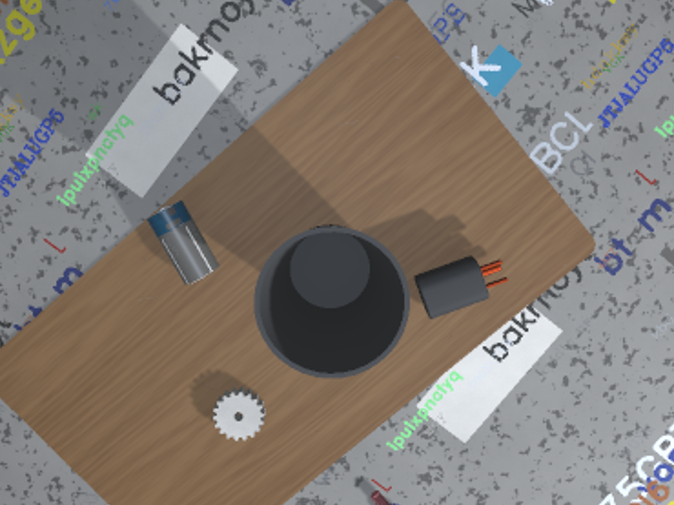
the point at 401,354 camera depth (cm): 52.4
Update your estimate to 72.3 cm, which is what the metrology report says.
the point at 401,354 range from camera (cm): 72.3
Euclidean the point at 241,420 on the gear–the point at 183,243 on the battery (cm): 18.1
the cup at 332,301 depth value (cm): 70.7
